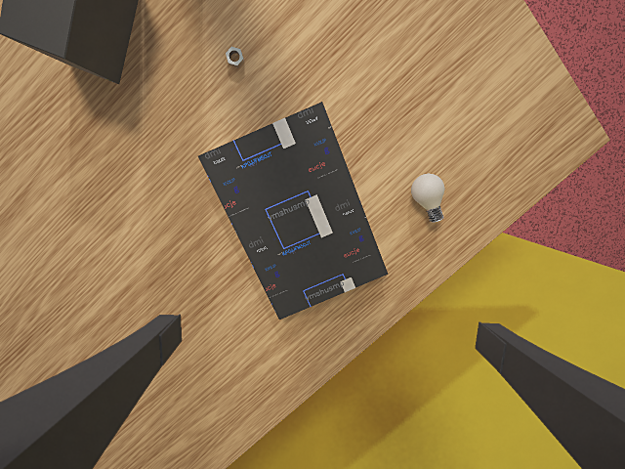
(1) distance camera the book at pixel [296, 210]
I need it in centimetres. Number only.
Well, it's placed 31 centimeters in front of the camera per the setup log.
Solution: 31
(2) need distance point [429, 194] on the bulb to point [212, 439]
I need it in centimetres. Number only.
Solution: 38.9
